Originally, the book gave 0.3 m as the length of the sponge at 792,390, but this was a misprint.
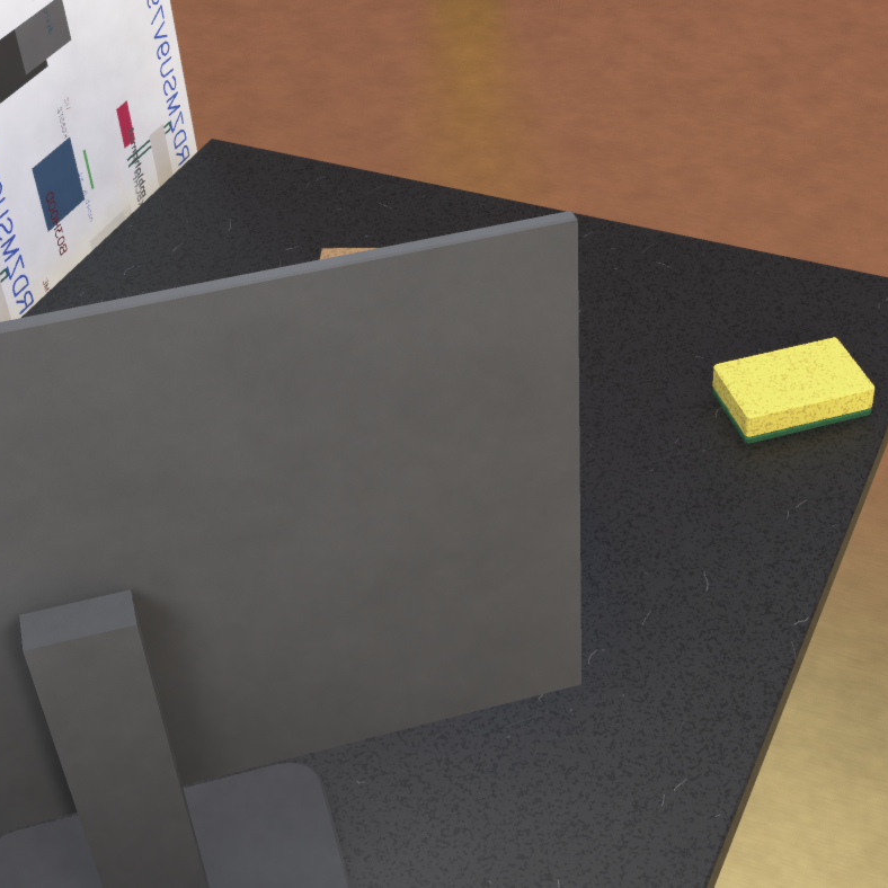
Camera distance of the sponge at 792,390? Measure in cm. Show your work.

True size: about 11.7 cm
Endpoints: (721, 406), (862, 373)
Size in pixels = sqrt((862 - 721)^2 + (406 - 373)^2) = 145 px
Focal length: about 1650 px
Depth = focal length * true size / size in pixels = 1650 * 11.7 / 145 = 133.1 cm
